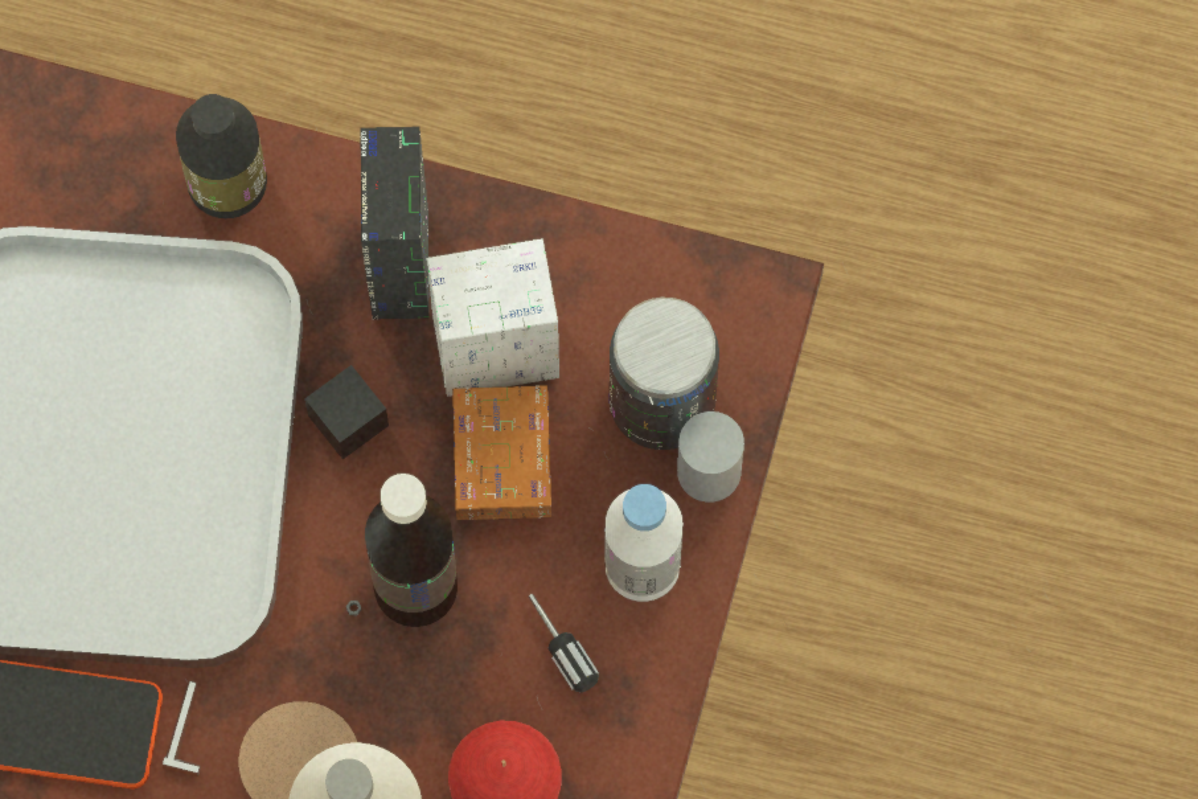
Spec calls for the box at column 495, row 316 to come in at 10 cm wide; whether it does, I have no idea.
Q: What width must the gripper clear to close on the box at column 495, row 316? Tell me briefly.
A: Width-wise, the box at column 495, row 316 comes in at 8 cm.
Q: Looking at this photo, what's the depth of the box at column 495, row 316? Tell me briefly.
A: The depth of the box at column 495, row 316 is 327 cm.
